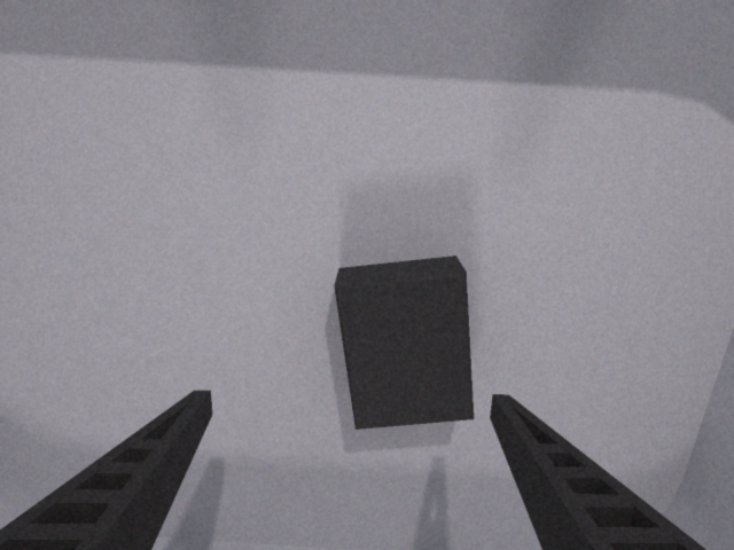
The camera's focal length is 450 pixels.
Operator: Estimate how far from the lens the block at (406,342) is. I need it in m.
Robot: 0.145
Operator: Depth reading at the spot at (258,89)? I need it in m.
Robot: 0.142
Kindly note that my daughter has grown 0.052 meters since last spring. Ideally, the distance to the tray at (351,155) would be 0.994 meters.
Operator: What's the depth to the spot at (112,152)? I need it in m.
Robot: 0.149
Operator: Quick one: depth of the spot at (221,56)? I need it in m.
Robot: 0.139
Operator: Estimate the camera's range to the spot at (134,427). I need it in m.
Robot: 0.182
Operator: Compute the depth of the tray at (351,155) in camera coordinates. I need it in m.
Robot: 0.147
